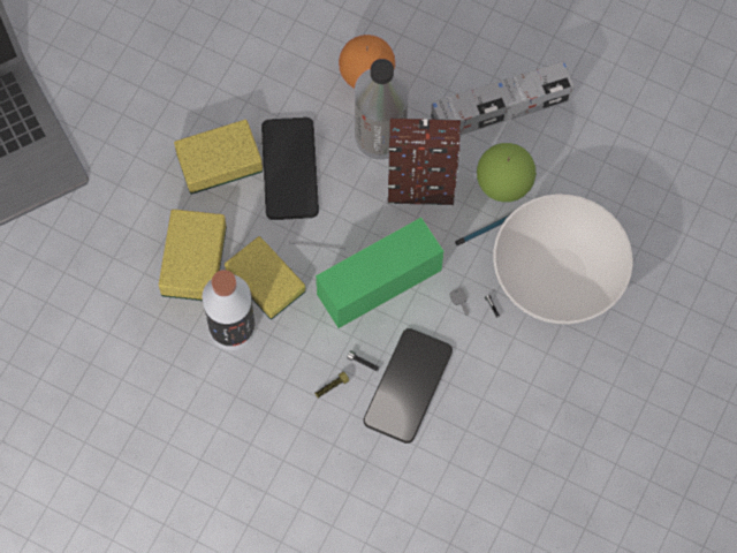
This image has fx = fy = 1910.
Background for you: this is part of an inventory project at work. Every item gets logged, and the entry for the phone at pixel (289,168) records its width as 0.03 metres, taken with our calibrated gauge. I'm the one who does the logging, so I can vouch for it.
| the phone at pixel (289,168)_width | 0.03 metres. |
